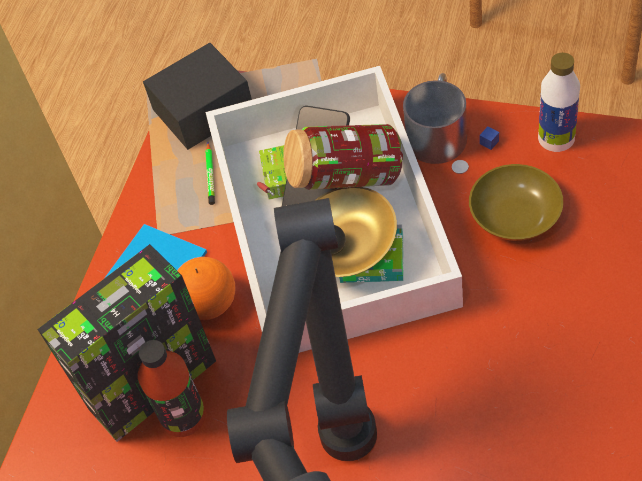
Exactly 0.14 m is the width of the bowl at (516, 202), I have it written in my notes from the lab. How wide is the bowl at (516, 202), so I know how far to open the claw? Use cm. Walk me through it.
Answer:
True size = 14.0 cm, as given
There's nothing to calculate: the width is 14.0 cm.
